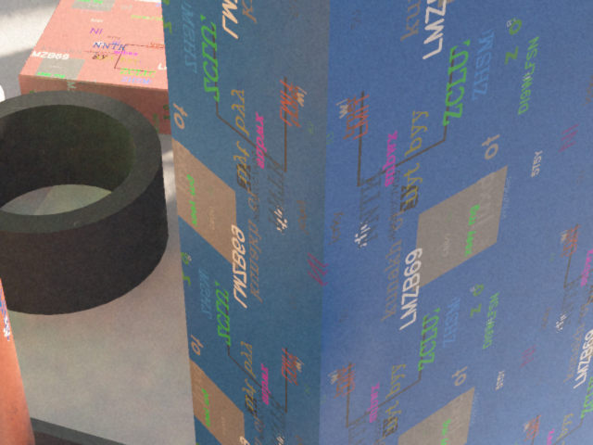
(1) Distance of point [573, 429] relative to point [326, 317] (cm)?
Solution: 15.2 cm
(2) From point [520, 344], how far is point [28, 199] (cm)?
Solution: 33.5 cm
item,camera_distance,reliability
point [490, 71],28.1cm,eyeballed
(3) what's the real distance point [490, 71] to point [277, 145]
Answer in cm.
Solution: 4.6 cm
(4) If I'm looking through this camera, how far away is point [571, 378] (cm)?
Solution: 36.7 cm
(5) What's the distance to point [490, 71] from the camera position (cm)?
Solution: 25.5 cm
